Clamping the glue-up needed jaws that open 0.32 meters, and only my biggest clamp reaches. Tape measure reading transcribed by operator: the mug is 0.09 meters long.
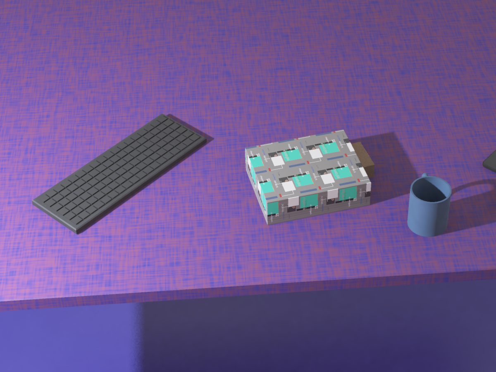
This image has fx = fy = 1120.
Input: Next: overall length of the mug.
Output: 0.09 meters
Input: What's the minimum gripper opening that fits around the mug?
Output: about 0.06 meters
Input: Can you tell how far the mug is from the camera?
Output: about 1.61 meters
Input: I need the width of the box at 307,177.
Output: about 0.17 meters
